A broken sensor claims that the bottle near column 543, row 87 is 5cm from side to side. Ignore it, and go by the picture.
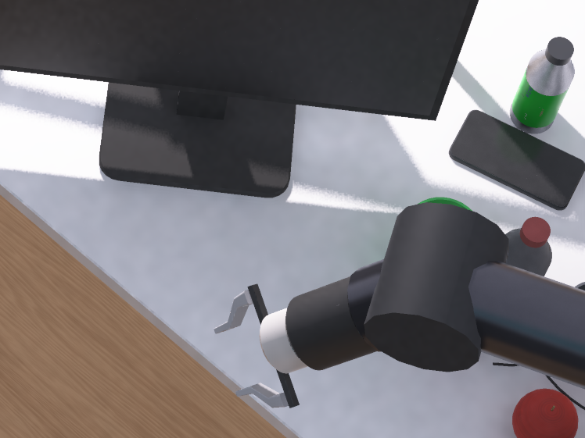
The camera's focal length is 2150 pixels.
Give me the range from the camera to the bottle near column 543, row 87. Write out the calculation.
True size ≈ 5.2 cm
Endpoints: (523, 75), (566, 94)
Size in the image = √((566 − 523)² + (94 − 75)²) = 47 px
Depth = focal length × true size ÷ size in the image = 2150 × 5.2 ÷ 47 = 237.9 cm
